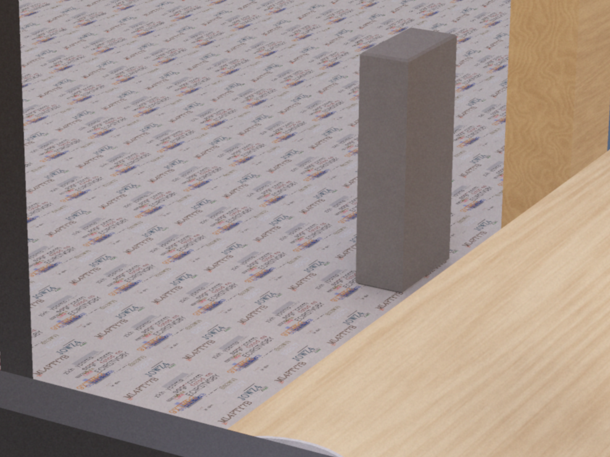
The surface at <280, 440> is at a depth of 1.56m.
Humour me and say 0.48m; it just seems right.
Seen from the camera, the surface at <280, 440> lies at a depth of 1.56m.
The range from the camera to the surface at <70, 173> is 4.32m.
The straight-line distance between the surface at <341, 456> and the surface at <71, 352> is 2.03m.
